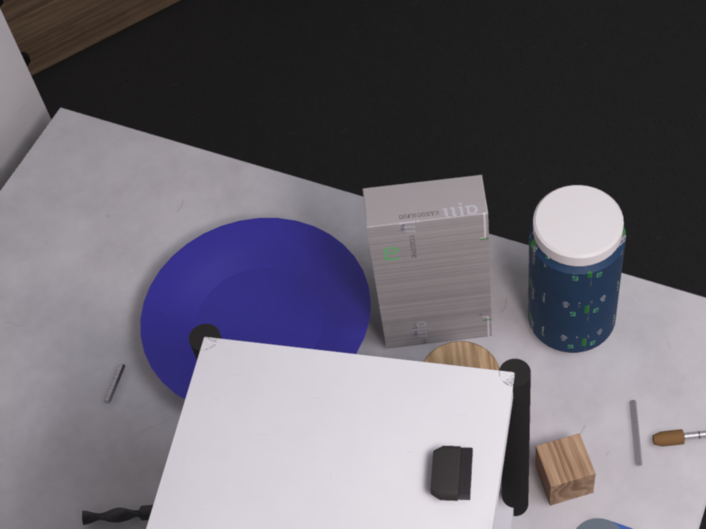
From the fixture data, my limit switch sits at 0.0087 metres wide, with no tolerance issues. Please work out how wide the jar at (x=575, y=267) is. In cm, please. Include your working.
Depth ≈ 102.8 cm
Edge pixels: (529, 267), (621, 270)
Span in the image = sqrt((621 - 529)^2 + (270 - 267)^2) = 92 px
Focal length ≈ 1290 px
Actual span = depth * span in the image / focal length = 102.8 * 92 / 1290 = 7.3 cm
